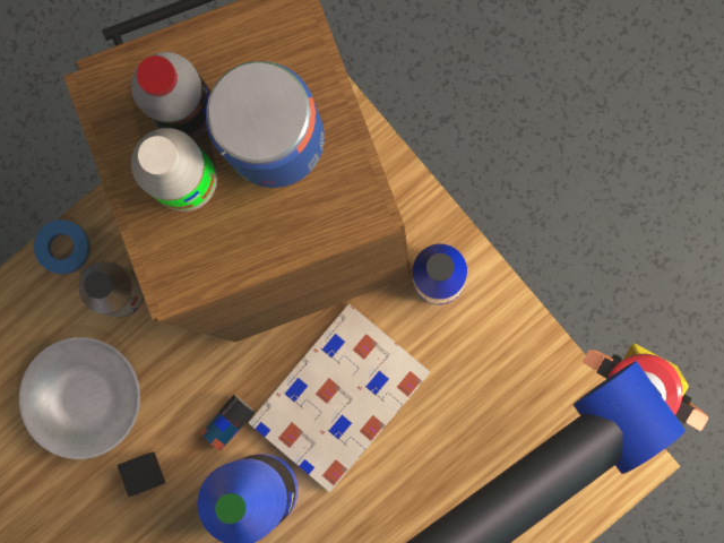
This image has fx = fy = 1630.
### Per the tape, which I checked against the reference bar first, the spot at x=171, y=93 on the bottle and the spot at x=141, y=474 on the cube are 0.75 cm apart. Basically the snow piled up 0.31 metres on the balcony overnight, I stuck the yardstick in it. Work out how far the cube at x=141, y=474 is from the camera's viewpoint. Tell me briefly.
1.92 metres, roughly.

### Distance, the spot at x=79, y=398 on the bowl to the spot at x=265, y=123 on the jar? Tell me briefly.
I'd say 0.79 metres.

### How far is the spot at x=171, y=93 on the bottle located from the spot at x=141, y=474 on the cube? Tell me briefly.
Roughly 0.75 metres. The 0.75 cm figure must have the wrong number or unit.

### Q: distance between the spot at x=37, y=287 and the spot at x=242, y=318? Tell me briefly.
roughly 0.41 metres

